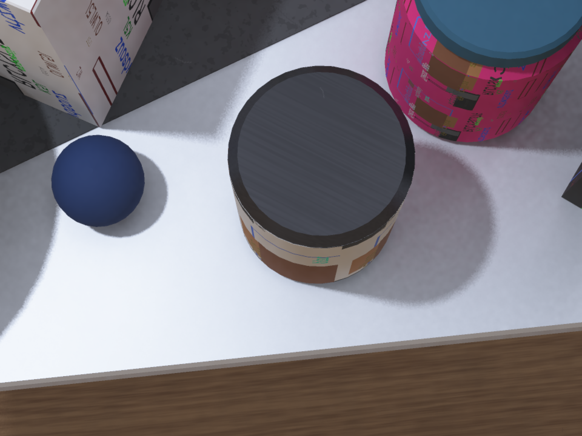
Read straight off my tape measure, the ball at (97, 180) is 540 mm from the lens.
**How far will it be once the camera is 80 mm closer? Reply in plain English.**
Going by the figure you gave, it's 460 mm.

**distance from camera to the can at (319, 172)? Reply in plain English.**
Measured from the camera, the can at (319, 172) is 471 mm away.

